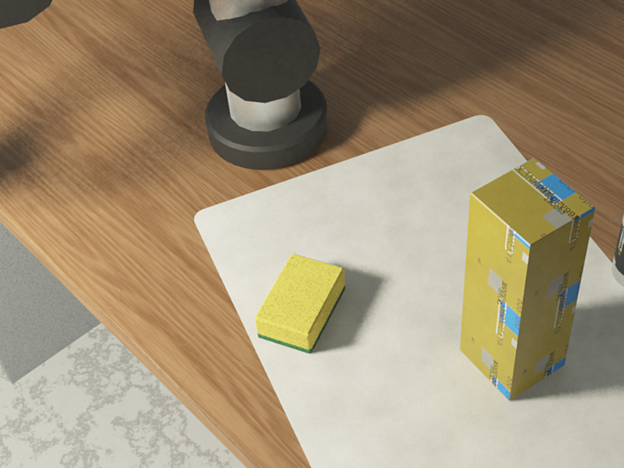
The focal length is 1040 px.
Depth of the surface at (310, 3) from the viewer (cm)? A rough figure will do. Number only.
135
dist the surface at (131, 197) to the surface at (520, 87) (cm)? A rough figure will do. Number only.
47
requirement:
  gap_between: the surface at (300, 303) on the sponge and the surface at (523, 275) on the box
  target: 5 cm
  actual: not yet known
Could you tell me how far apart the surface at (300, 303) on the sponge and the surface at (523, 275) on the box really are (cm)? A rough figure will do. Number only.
25
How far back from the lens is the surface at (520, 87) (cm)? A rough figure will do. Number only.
121
